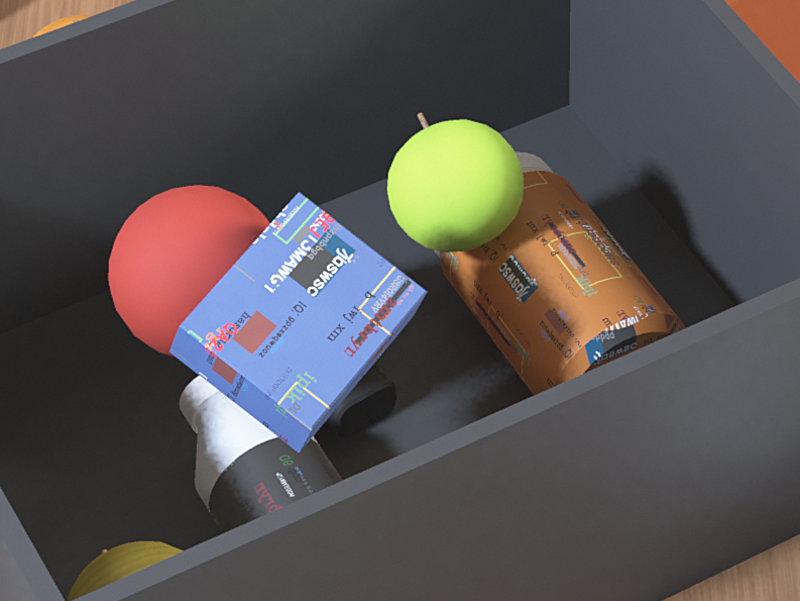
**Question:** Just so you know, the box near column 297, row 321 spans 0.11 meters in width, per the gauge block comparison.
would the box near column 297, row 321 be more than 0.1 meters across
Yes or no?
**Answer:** Yes.

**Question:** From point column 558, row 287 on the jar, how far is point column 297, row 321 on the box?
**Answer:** 0.2 meters.

